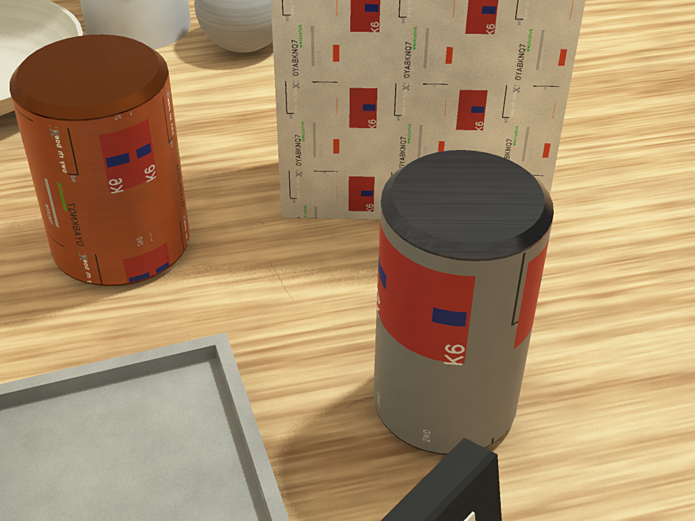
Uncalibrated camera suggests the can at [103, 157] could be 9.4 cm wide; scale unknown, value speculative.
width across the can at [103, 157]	7.2 cm.
